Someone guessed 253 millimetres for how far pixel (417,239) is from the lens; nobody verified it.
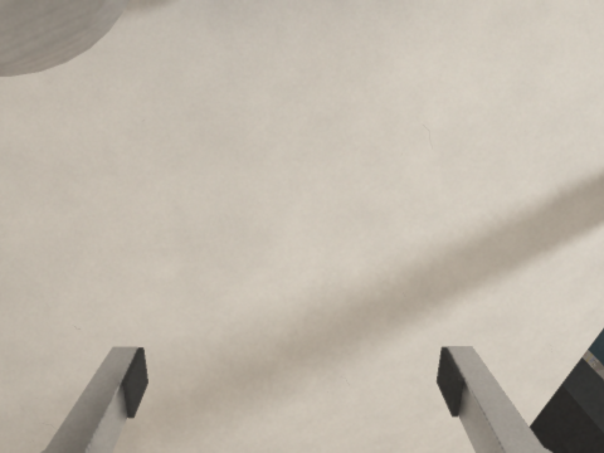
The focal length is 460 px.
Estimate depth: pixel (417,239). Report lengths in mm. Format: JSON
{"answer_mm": 337}
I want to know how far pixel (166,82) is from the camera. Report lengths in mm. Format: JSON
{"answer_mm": 221}
